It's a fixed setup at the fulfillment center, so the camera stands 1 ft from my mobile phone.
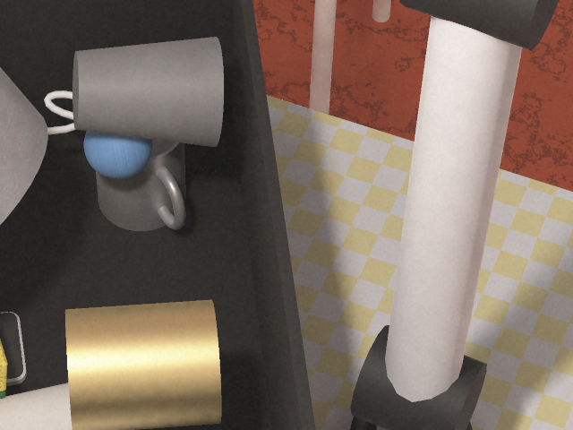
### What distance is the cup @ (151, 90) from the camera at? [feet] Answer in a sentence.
That's 4.8 ft.

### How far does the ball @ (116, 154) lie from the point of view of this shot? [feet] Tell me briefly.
Looks like 5 ft.

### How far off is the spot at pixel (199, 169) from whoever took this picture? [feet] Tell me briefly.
Somewhere near 5.5 ft.

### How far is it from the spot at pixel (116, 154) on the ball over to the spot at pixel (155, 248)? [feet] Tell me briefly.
Roughly 0.5 ft in a straight line.

